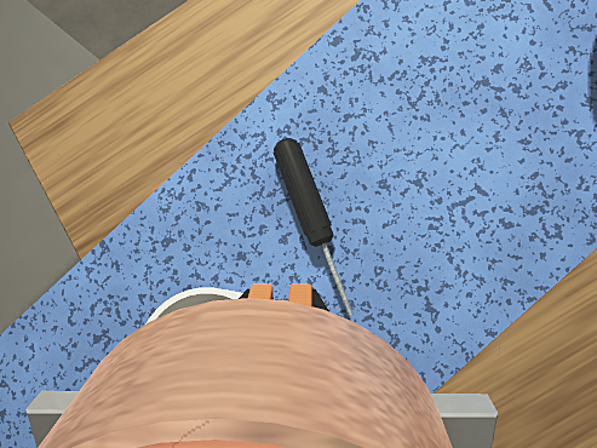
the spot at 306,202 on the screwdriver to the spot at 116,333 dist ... 17.3 cm
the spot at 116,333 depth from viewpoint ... 31.4 cm
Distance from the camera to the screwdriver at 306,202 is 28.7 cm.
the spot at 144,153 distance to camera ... 32.6 cm
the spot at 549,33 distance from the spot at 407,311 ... 22 cm
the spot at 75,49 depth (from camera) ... 132.3 cm
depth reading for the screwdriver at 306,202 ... 28.7 cm
